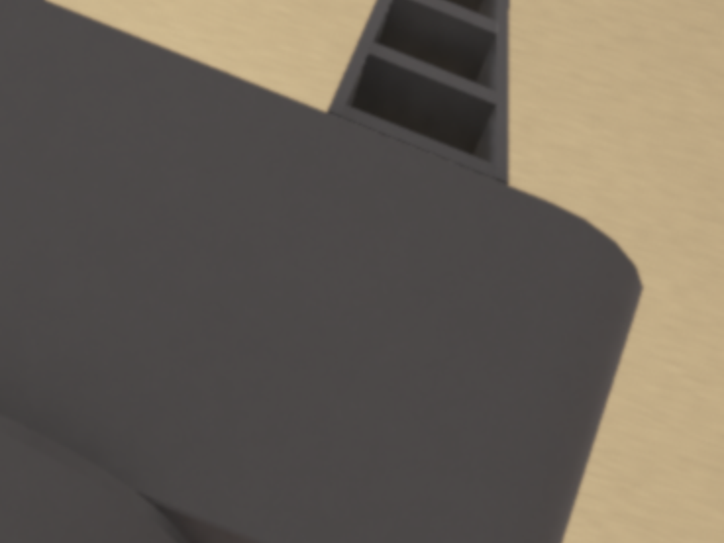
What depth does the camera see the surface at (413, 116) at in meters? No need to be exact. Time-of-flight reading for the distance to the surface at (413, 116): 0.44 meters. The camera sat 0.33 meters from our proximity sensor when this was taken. 0.44
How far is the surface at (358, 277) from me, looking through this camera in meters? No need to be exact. 0.38
